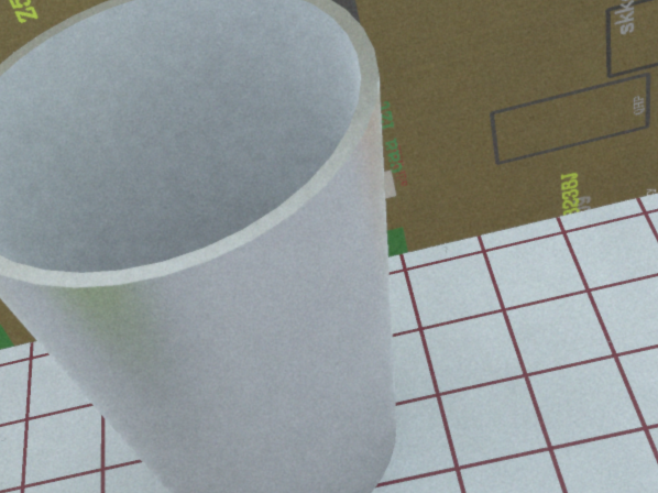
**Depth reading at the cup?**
It's about 24.4 cm away.

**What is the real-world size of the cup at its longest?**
It comes to about 10.8 cm.

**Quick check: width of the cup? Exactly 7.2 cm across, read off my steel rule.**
7.2 cm

